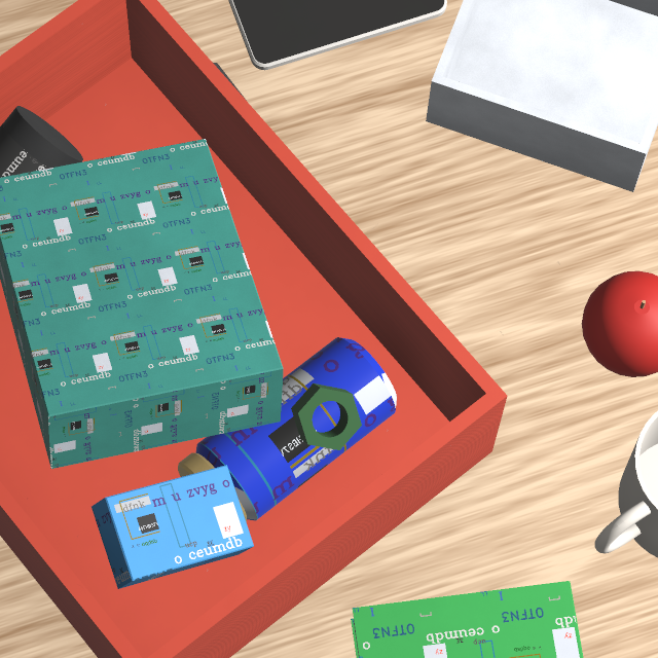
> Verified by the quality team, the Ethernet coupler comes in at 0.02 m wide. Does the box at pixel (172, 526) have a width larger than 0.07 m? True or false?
false
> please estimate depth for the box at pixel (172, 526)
1.75 m
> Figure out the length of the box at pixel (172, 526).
0.09 m
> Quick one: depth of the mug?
1.85 m
